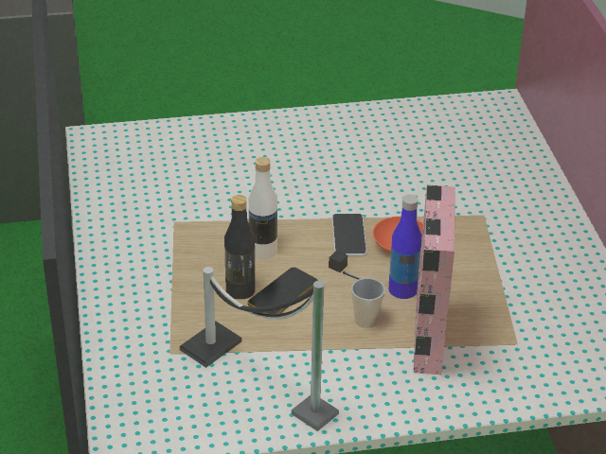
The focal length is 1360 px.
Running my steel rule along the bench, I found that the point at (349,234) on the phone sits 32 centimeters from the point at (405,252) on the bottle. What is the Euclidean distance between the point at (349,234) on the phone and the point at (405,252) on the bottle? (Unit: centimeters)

32 centimeters.

